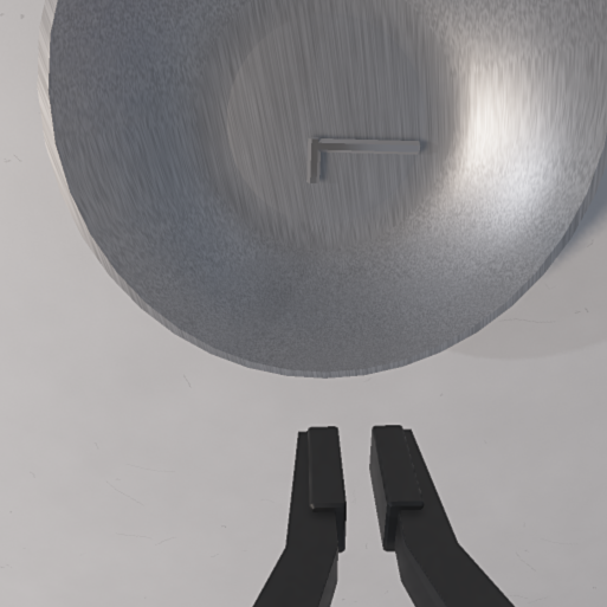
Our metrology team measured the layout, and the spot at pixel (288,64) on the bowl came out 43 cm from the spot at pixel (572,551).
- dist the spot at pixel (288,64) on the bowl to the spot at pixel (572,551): 43 cm
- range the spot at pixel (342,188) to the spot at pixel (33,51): 15.8 cm
